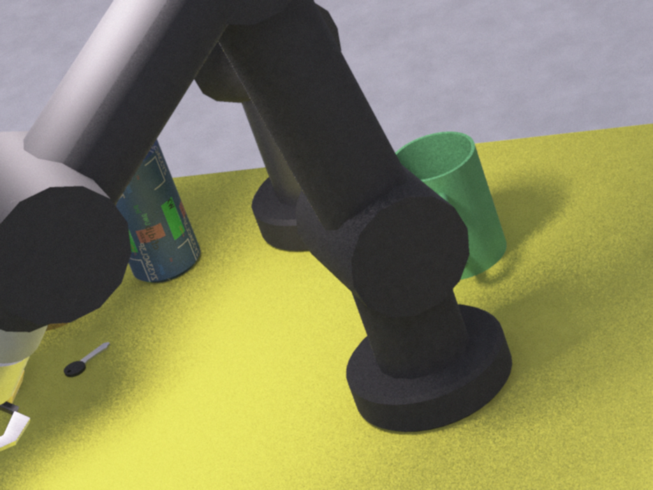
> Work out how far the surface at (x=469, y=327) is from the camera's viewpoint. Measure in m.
2.11 metres
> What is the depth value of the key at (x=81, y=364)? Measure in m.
2.31 metres
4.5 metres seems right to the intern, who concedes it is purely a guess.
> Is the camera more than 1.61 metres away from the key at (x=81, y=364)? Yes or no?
Yes
